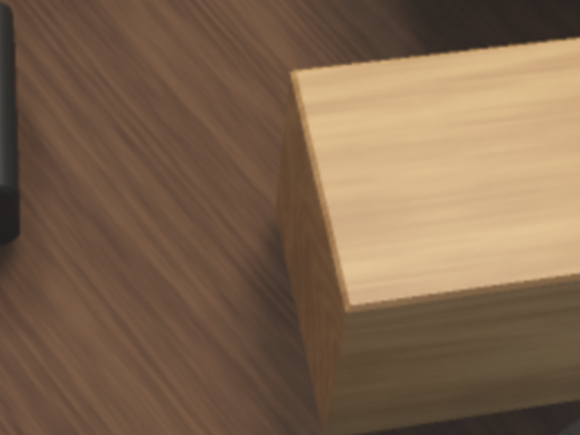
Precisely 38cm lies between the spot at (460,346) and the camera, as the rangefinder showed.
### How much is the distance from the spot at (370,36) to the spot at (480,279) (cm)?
10.4

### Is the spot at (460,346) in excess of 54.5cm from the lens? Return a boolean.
False

